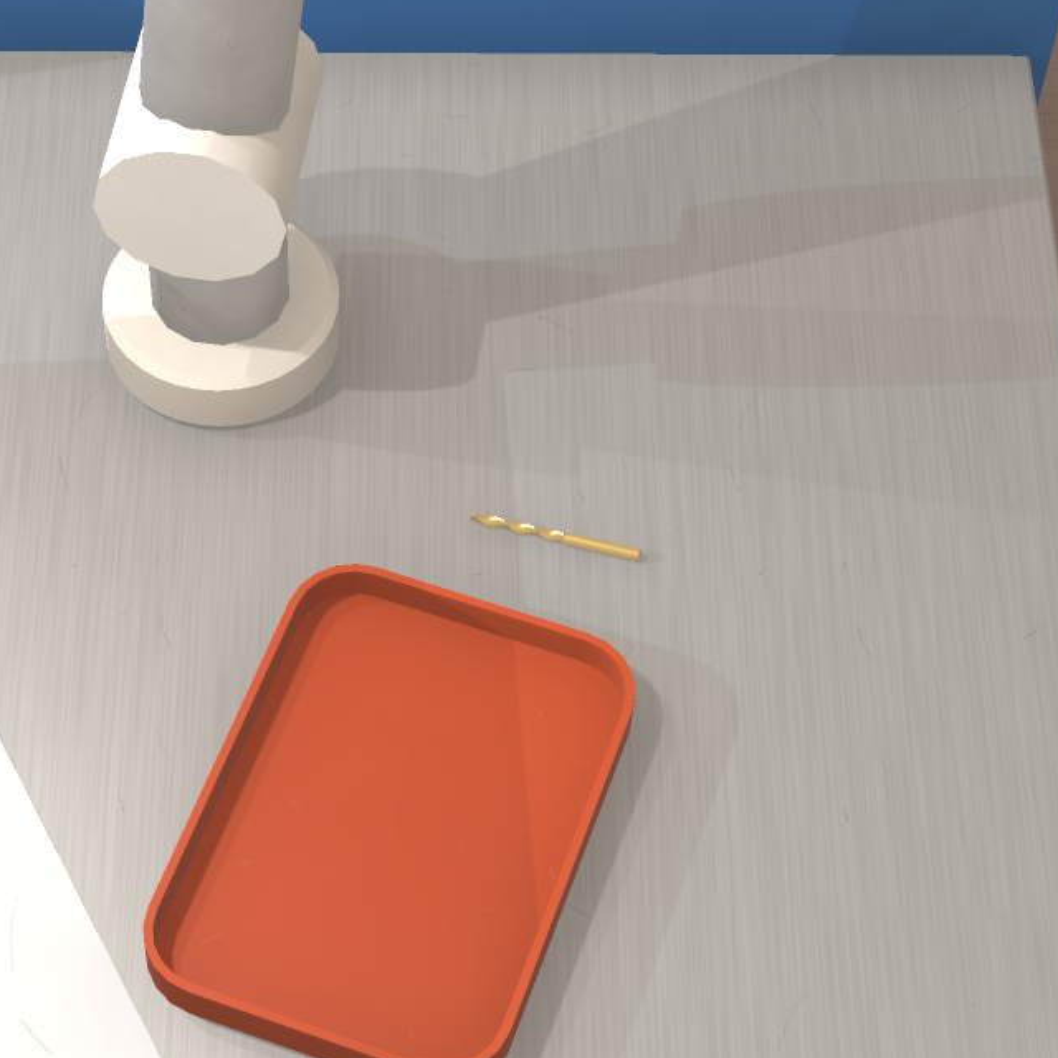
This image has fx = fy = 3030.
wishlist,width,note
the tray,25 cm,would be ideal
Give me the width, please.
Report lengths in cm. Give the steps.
Depth: about 124.2 cm
Edges: (217, 758), (567, 891)
Apparent span = sqrt((567 - 217)^2 + (891 - 758)^2) = 374 px
Physical span = depth * apparent span / focal length = 124.2 * 374 / 3030 = 15.3 cm
